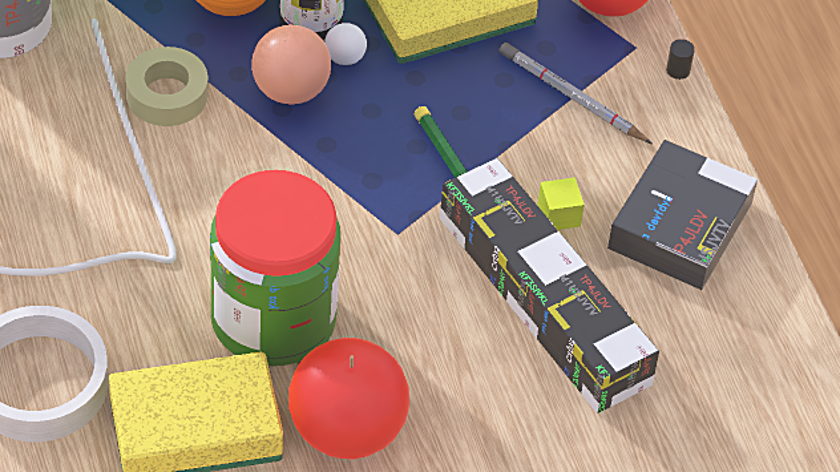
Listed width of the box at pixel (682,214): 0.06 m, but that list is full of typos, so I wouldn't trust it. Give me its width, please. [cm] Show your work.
Depth: about 189.7 cm
Endpoints: (632, 191), (733, 236)
Apparent span = sqrt((733 - 632)^2 + (236 - 191)^2) = 111 px
Focal length: about 2770 px
Physical span = depth * apparent span / focal length = 189.7 * 111 / 2770 = 7.6 cm
